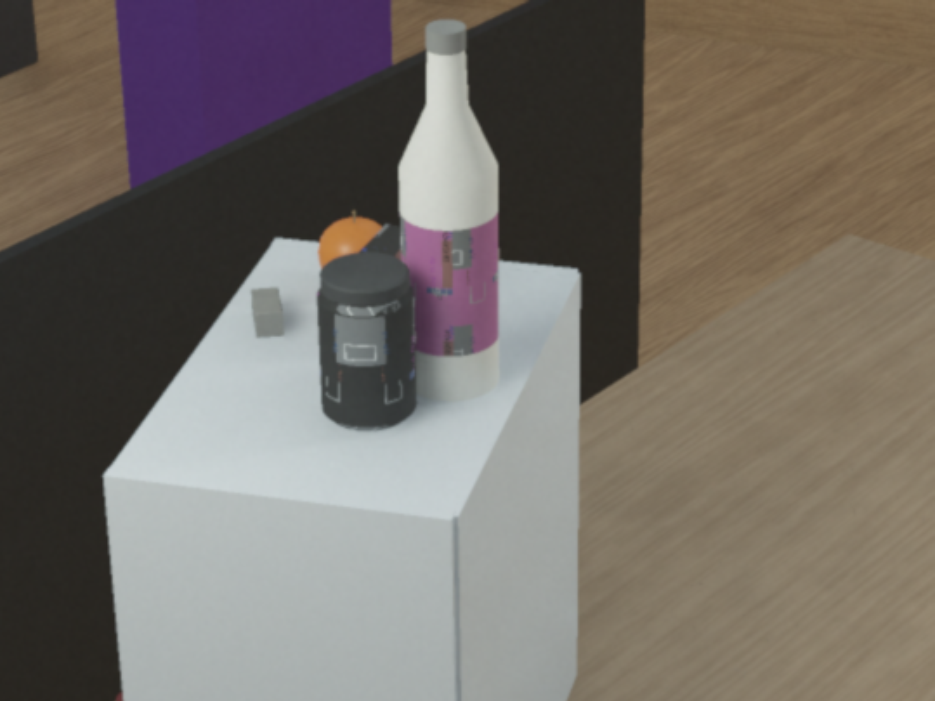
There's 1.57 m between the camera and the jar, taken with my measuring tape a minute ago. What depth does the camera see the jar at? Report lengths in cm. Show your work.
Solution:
Depth = 157.0 cm (your figure)
Answer: 157.0 cm
